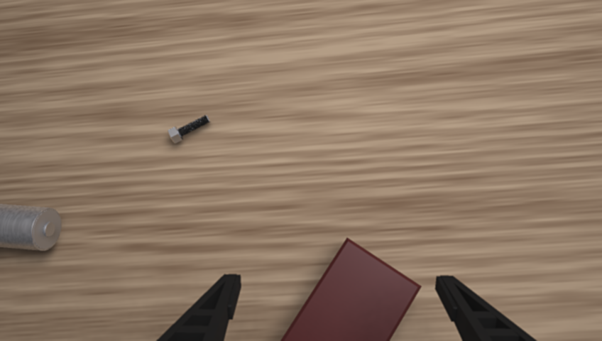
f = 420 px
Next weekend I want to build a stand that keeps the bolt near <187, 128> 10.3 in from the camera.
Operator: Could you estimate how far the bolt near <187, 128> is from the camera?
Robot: roughly 8.7 in
